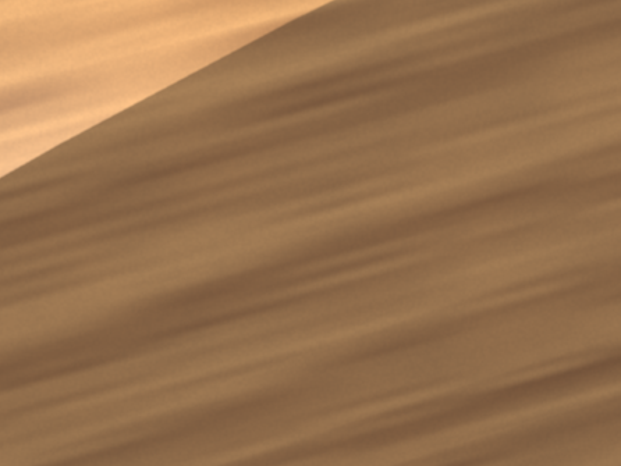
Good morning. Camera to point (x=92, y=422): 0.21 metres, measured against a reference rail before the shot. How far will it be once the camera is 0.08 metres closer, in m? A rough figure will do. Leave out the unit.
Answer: 0.13
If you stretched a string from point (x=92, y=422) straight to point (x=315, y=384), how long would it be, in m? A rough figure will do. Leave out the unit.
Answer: 0.05
